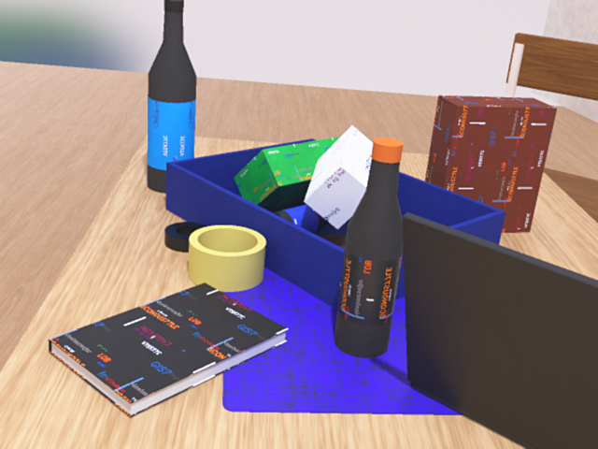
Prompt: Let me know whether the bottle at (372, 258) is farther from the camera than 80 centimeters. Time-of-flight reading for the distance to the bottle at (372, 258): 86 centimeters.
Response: yes

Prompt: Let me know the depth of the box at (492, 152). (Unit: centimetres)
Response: 127 centimeters

